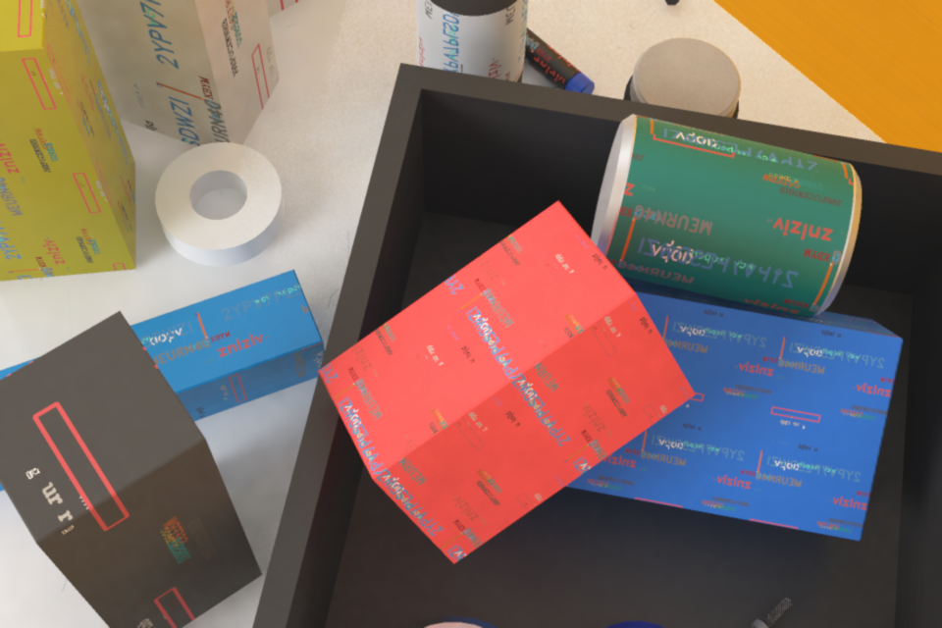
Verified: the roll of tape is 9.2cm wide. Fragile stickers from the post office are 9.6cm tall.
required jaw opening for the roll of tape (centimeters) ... 9.2
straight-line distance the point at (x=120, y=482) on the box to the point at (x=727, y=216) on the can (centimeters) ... 37.9
